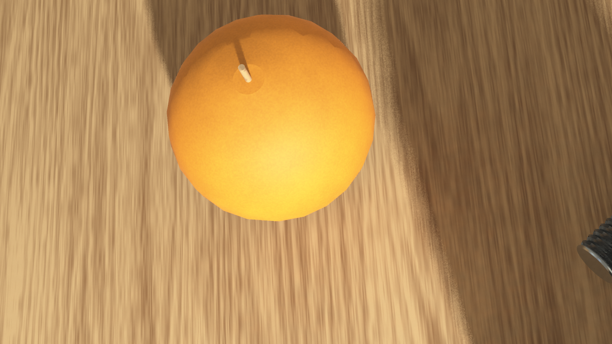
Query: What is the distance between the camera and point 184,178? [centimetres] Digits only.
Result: 38.7
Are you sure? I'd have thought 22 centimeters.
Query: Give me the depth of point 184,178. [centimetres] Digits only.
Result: 38.7
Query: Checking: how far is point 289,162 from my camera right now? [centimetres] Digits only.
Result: 30.9
